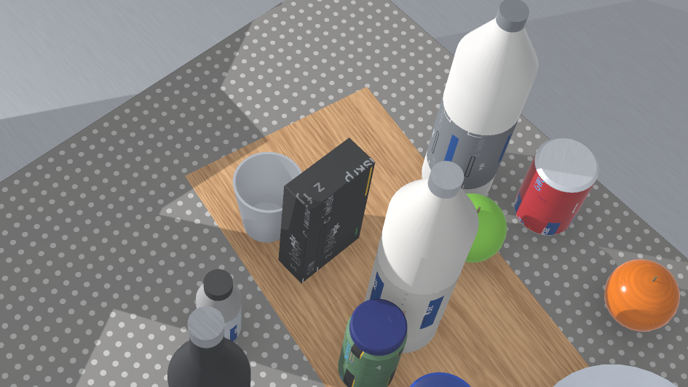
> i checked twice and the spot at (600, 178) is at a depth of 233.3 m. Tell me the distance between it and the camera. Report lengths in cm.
Roughly 233.3 centimetres. The 233.3 m figure must have the wrong number or unit.
